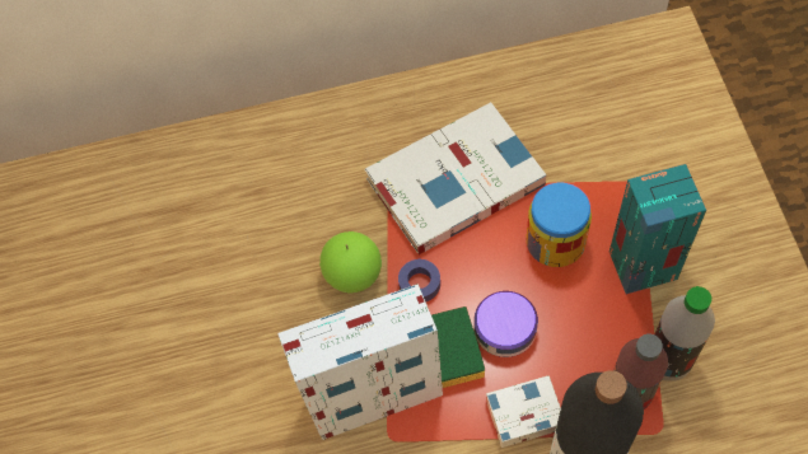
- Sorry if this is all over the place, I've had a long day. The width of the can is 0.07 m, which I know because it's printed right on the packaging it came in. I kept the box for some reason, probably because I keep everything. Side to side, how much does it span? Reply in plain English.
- 0.07 m wide.
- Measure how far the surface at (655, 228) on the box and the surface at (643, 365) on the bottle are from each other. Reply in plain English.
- Straight line: 0.14 m.
